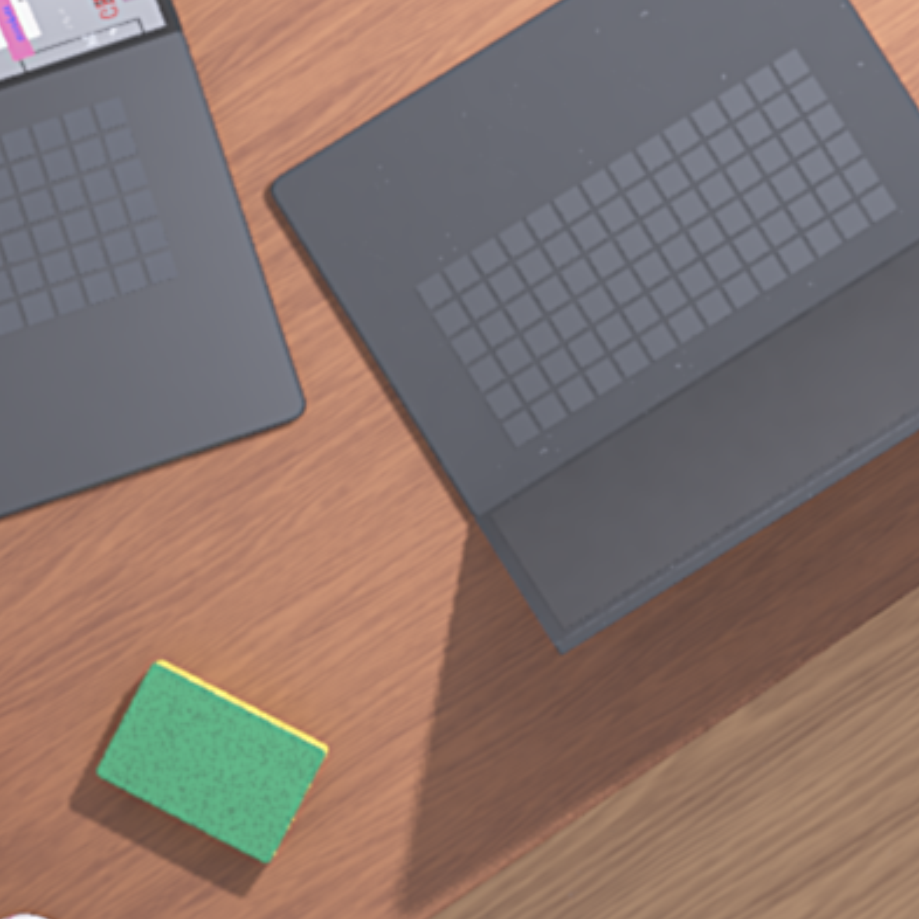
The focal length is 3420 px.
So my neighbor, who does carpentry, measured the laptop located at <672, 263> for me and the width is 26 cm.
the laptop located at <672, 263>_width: 26 cm
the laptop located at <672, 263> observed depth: 149 cm
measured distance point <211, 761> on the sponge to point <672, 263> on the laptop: 29 cm
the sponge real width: 6 cm
